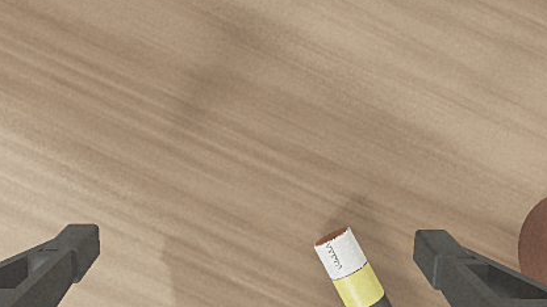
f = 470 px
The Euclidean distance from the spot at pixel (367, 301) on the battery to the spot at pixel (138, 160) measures 9 cm.
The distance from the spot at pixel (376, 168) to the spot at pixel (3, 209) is 14 cm.
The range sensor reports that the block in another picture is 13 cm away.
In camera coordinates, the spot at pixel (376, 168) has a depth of 18 cm.
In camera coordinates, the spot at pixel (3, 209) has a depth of 16 cm.
